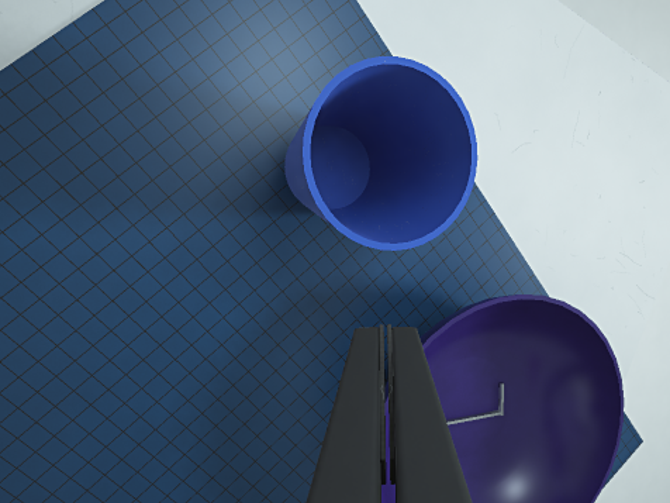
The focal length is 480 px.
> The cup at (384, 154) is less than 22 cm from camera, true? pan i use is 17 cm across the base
no
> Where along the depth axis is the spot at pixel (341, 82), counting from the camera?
approx. 19 cm
